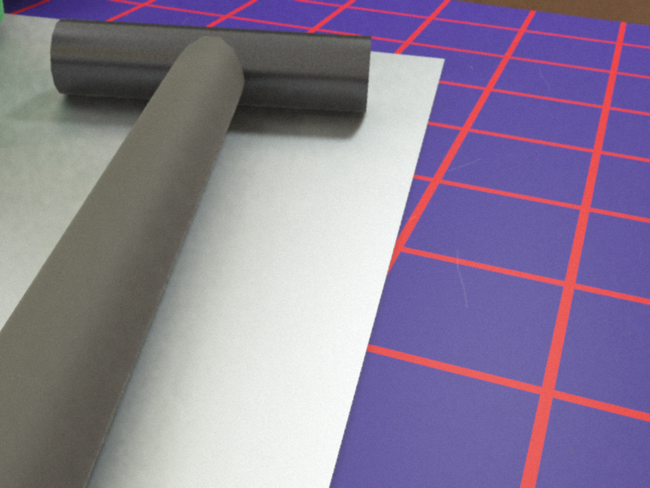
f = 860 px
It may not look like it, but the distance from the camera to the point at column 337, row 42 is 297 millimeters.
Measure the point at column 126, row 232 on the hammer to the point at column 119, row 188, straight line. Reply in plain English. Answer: Measured in 3D, the distance from the point at column 126, row 232 on the hammer to the point at column 119, row 188 is 18 millimeters.
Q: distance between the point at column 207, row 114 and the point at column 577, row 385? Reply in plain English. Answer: The direct distance between the point at column 207, row 114 and the point at column 577, row 385 works out to 127 millimeters.
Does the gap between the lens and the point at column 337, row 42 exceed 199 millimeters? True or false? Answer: true
